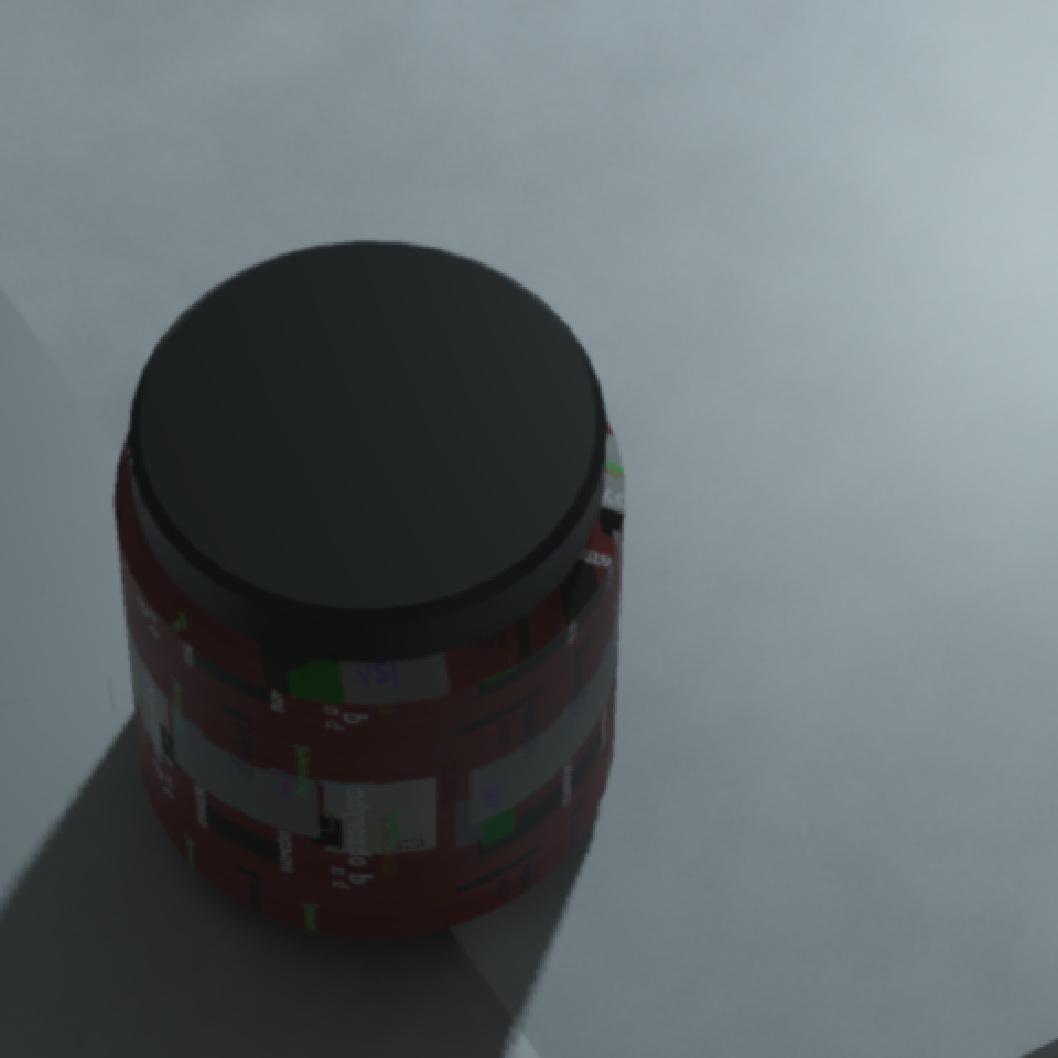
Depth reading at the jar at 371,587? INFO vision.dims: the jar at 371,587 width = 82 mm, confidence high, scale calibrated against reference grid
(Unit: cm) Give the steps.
Actual span ≈ 8.2 cm (given)
Endpoints: (122, 588), (620, 588)
Apparent span = 620 − 122 = 498 px
Focal length ≈ 4920 px
Depth = focal length × actual span / apparent span = 4920 × 8.2 / 498 = 81.0 cm
